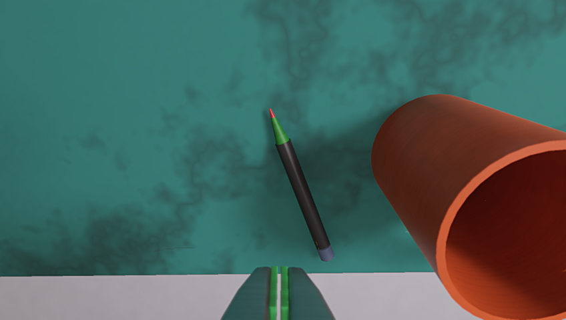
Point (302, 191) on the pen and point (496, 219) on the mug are 10.3 cm apart.
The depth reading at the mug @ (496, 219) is 18.7 cm.
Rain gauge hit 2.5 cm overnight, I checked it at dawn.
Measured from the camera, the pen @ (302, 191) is 21.1 cm away.
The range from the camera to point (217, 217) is 22.7 cm.
